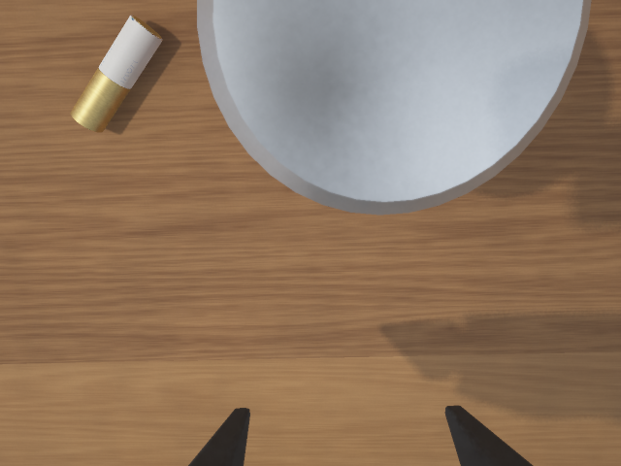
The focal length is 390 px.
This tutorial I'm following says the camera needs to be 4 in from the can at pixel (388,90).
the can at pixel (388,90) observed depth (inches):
3
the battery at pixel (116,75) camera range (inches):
6
